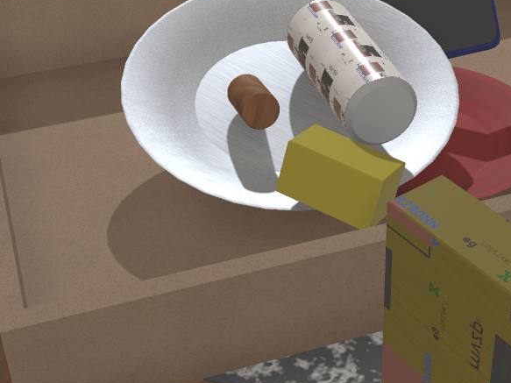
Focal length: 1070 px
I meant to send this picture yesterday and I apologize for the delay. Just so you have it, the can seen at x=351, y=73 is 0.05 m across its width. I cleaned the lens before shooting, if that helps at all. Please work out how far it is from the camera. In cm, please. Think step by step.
Actual span = 5.0 cm (from the question)
Edges: (321, 95), (378, 48)
Apparent span = √((378 - 321)² + (95 - 48)²) = 74 px
Depth = focal length · actual span / apparent span = 1070 · 5.0 / 74 = 72.3 cm
